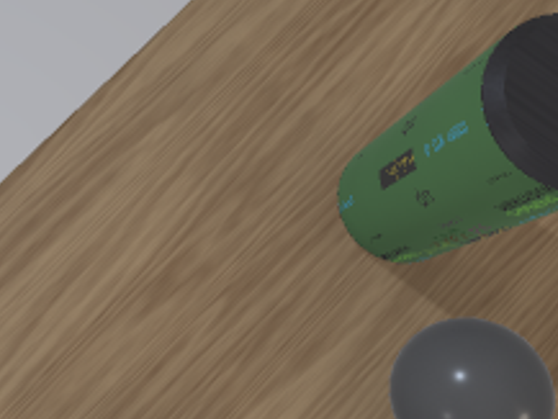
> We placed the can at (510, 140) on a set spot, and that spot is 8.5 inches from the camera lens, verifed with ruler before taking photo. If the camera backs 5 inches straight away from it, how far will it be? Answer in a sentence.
That comes to 13.5 inches.
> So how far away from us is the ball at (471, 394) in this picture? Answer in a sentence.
In camera coordinates, the ball at (471, 394) has a depth of 10.7 inches.
